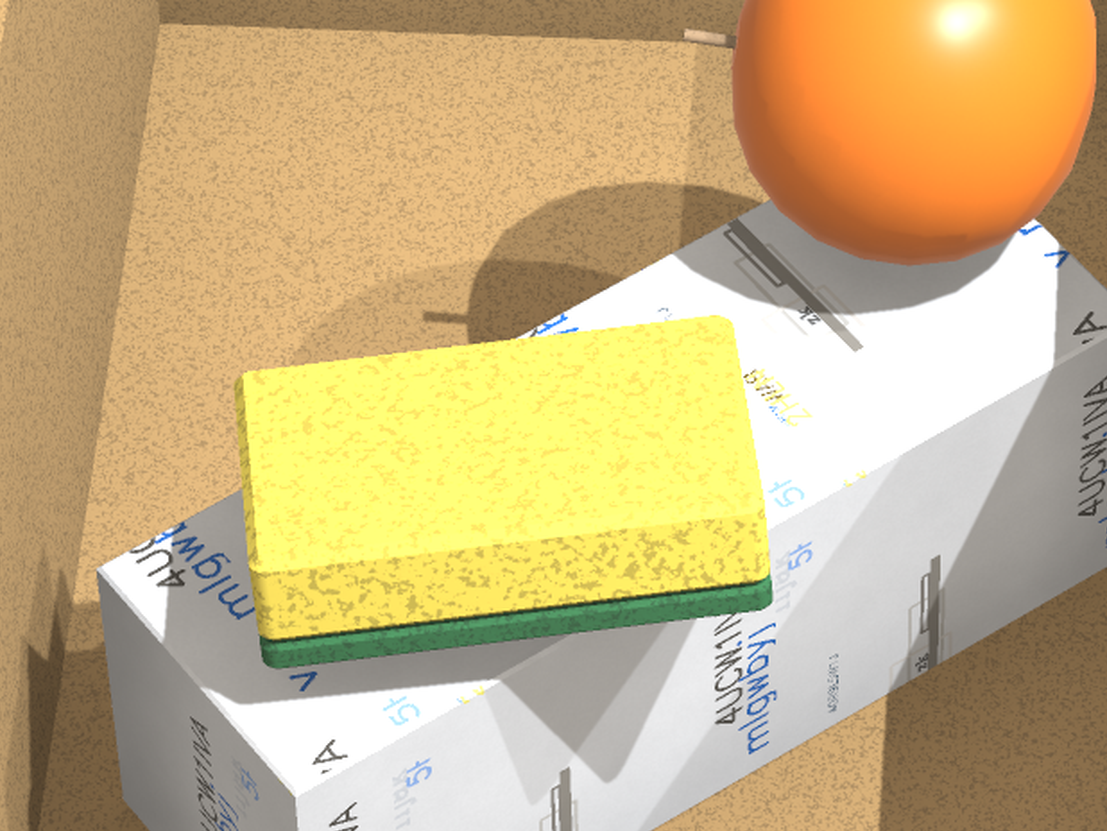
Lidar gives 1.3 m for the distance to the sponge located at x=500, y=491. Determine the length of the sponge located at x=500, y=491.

0.1 m

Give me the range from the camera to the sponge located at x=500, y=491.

1.3 m

